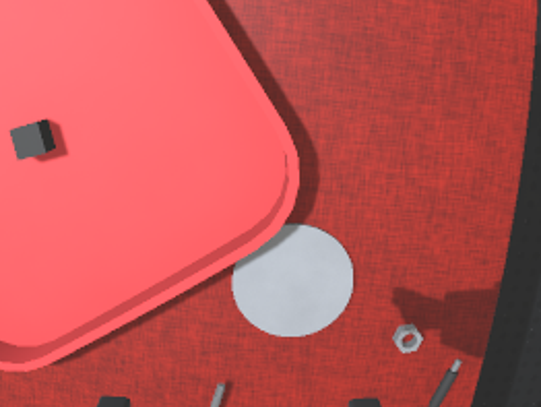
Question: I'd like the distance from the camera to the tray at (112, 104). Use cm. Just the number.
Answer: 39.8

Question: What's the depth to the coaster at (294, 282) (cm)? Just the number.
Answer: 43.4

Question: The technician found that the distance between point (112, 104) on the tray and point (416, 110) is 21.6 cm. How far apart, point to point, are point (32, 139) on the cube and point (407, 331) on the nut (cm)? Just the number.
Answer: 31

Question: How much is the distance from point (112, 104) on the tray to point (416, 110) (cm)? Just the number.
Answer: 21.6

